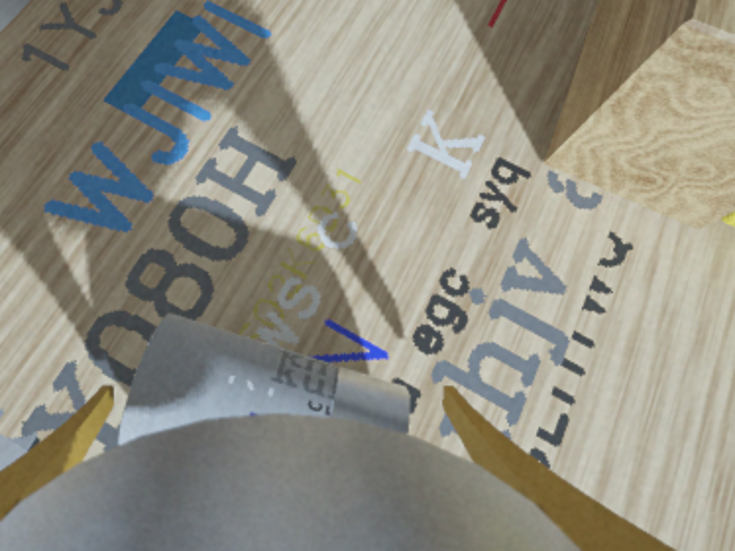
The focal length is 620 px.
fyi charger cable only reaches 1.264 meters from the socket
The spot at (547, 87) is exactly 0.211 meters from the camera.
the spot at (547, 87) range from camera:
0.211 meters
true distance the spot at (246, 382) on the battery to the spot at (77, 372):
0.055 meters
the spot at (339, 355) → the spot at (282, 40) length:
0.105 meters
